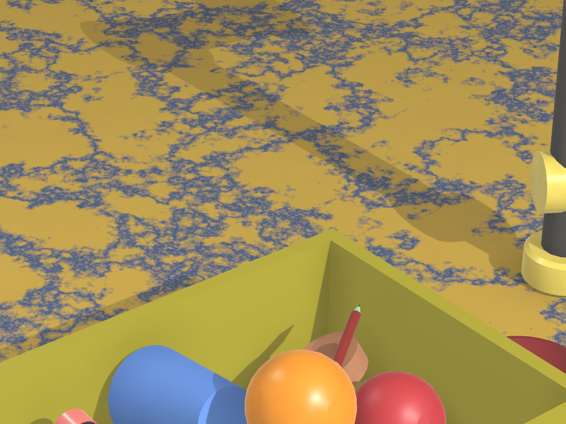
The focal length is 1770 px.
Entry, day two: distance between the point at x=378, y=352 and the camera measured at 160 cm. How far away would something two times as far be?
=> 320 cm.
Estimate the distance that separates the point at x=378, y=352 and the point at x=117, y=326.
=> Approx. 26 cm.
